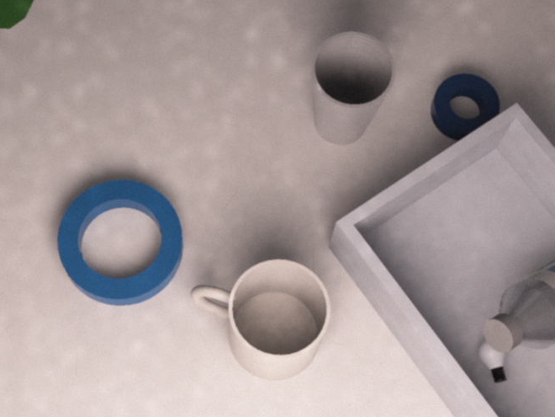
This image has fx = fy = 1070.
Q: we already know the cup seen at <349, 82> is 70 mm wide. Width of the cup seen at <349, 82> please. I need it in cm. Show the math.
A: True size: about 7.0 cm (your figure)
No estimate is needed, so the answer is 7.0 cm.
